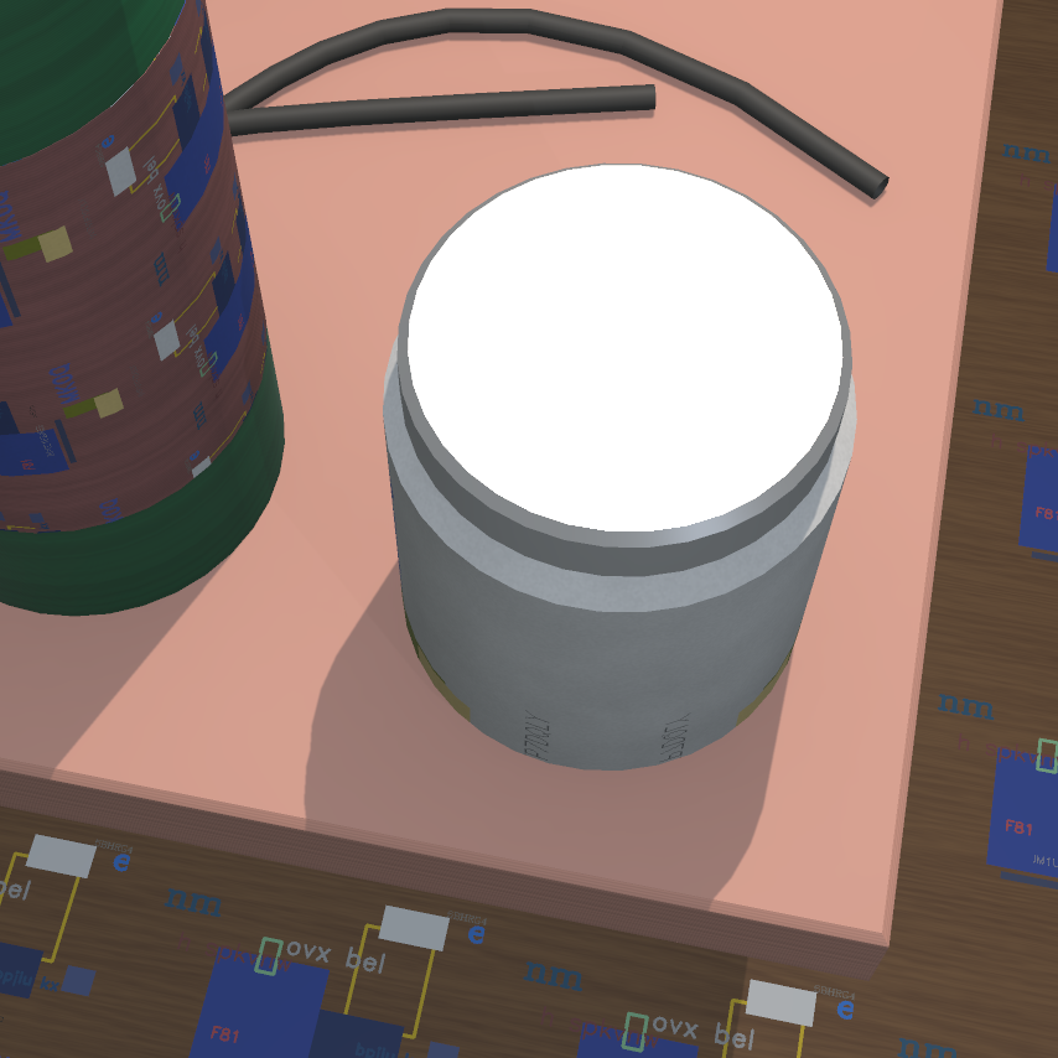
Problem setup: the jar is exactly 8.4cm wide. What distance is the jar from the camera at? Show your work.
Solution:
Real size ≈ 8.4 cm (your figure)
Edge pixels: (391, 484), (853, 447)
Size in the image = sqrt((853 - 391)^2 + (484 - 447)^2) = 463 px
Focal length ≈ 2040 px
Depth = focal length * real size / size in the image = 2040 * 8.4 / 463 = 37.0 cm
